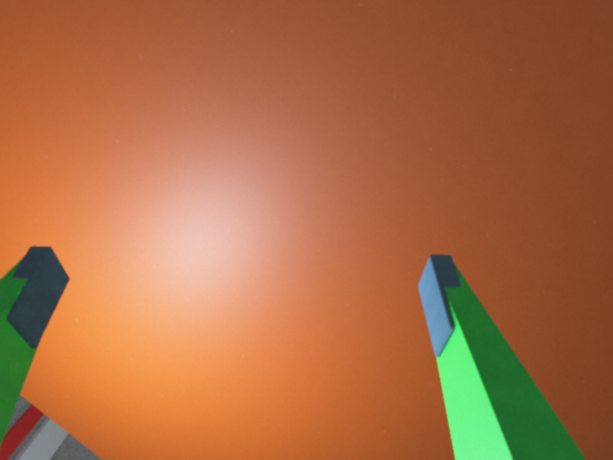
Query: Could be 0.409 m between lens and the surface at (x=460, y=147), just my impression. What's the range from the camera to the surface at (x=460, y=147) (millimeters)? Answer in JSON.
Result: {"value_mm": 367}
